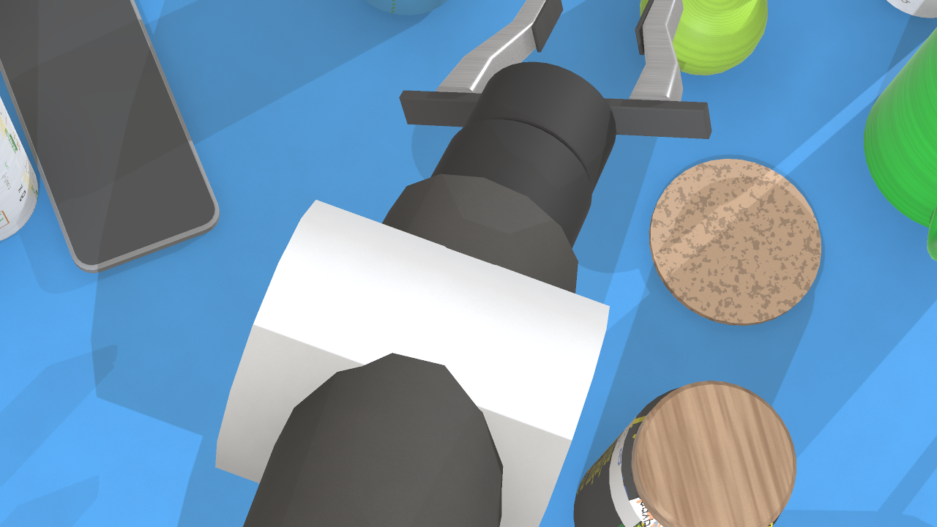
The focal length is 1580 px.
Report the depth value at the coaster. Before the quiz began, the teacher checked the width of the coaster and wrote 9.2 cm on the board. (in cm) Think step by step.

True size ≈ 9.2 cm (your figure)
Endpoints: (673, 180), (796, 303)
Size in pixels = √((796 − 673)² + (303 − 180)²) = 174 px
Depth = focal length × true size / size in pixels = 1580 × 9.2 / 174 = 83.5 cm
